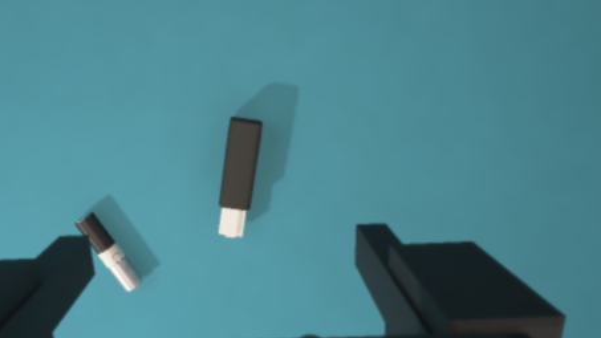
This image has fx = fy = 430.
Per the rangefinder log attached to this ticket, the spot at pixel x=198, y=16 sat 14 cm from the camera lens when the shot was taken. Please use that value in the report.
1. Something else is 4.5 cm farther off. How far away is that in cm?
18.5 cm.
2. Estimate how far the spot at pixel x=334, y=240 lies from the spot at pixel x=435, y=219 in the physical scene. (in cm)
Roughly 3.9 cm.
